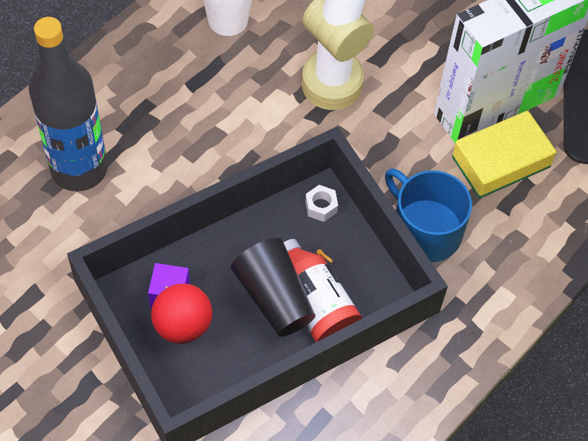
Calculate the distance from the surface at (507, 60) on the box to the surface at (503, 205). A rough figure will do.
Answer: About 0.2 m.
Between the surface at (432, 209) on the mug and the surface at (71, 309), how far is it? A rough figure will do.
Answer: About 0.5 m.
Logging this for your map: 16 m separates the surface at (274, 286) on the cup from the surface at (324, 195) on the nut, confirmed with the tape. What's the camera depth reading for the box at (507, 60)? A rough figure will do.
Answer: About 1.6 m.
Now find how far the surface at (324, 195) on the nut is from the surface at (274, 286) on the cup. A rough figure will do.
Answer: It looks closer to 0.2 m, so I'd double-check that 16 m.
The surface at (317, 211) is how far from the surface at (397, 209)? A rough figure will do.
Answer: About 0.1 m.
